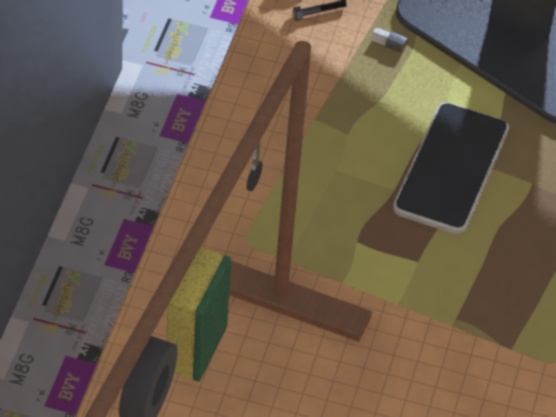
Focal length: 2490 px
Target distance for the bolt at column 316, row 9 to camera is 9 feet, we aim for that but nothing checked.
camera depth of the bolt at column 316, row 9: 8 feet.
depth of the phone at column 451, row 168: 7 feet.
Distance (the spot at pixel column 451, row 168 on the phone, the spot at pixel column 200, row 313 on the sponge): 2 feet.
